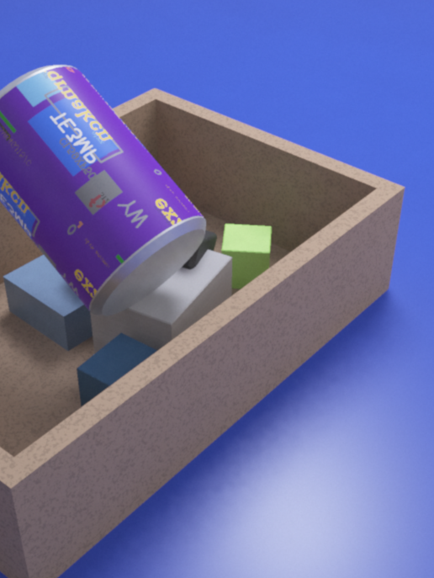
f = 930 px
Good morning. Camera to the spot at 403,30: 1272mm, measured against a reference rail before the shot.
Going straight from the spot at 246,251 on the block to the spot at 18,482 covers 336mm.
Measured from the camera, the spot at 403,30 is 1272mm away.
